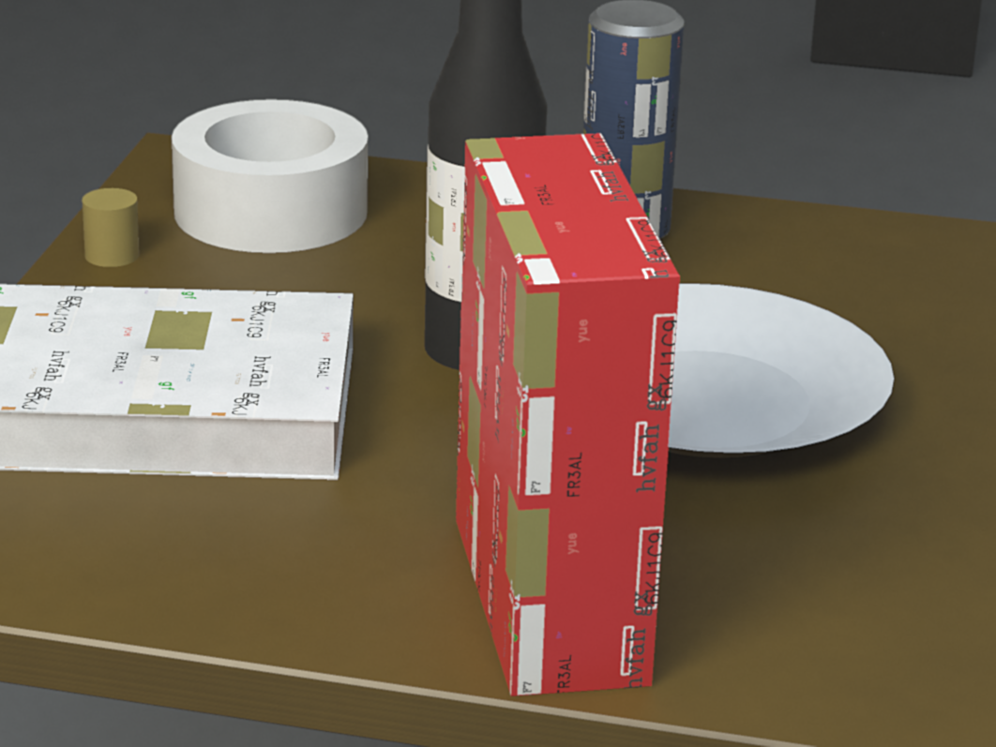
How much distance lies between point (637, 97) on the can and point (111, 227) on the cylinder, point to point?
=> Around 30.2cm.
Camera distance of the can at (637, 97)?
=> Around 143.2cm.
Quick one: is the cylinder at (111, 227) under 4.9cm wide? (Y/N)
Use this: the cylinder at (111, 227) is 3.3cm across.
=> Y.
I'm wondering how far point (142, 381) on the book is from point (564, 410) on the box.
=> Around 33.2cm.
